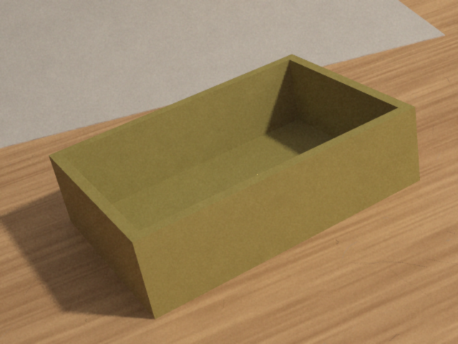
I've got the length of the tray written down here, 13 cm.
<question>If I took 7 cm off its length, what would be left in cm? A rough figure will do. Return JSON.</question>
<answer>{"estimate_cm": 6}</answer>
